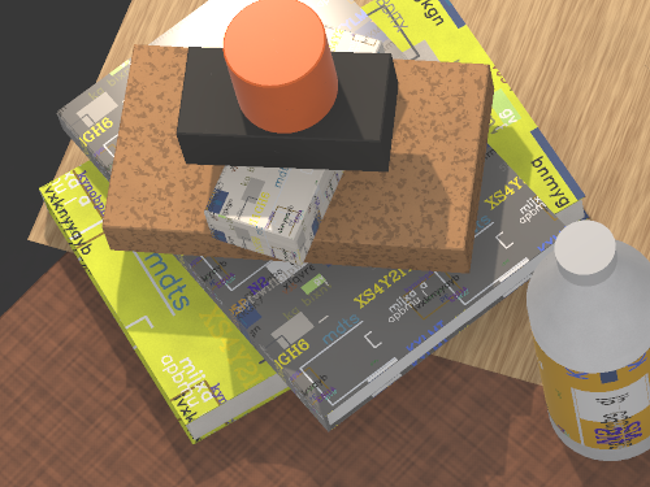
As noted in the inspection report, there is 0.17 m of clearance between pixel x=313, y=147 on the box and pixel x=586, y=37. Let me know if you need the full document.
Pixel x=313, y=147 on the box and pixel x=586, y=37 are 0.17 m apart.
